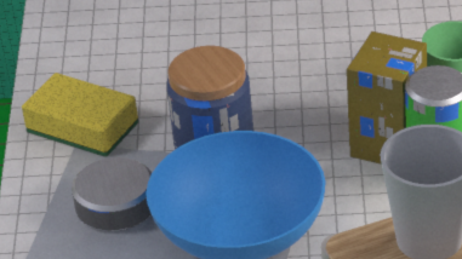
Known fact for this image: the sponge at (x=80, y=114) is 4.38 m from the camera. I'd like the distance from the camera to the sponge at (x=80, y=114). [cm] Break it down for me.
Depth = 438.0 cm (given)
No estimate is needed, so the answer is 438.0 cm.
